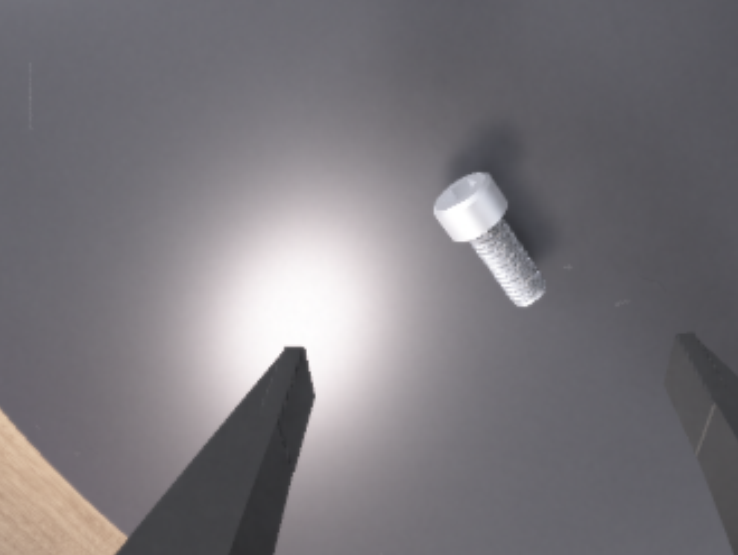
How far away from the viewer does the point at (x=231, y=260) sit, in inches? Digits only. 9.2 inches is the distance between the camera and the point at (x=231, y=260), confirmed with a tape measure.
9.2

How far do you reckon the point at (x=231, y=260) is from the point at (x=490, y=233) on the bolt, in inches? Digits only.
4.3

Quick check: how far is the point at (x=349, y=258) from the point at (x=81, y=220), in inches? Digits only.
5

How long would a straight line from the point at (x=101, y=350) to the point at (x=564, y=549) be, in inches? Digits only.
12.1

